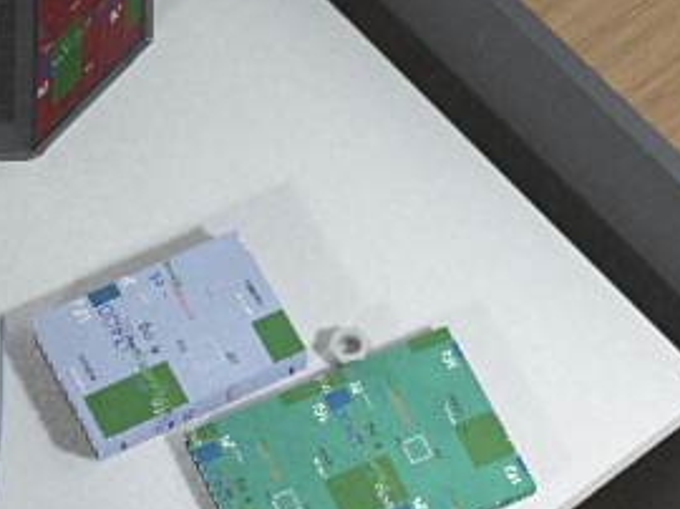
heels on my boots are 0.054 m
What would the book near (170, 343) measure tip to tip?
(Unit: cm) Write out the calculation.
Distance: about 240.2 cm
Edges: (60, 392), (274, 296)
Size in the image = sqrt((274 - 60)^2 + (392 - 296)^2) = 235 px
Focal length: about 2890 px
True size = distance * size in the image / focal length = 240.2 * 235 / 2890 = 19.5 cm
